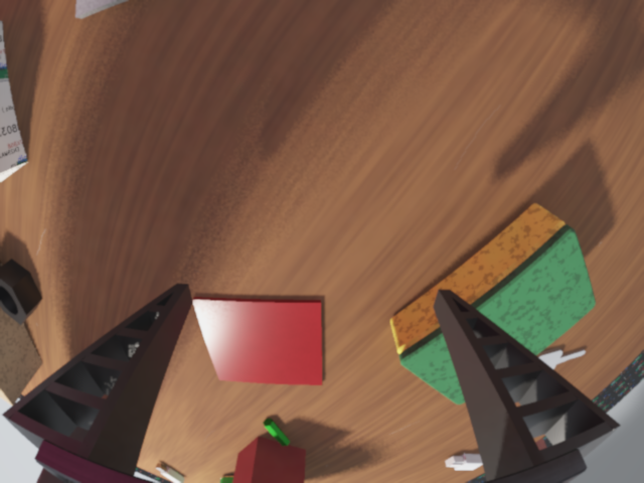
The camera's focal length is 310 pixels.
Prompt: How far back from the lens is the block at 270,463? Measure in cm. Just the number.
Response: 19.4

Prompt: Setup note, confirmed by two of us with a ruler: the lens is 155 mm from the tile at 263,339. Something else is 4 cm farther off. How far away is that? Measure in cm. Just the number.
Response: 19.5

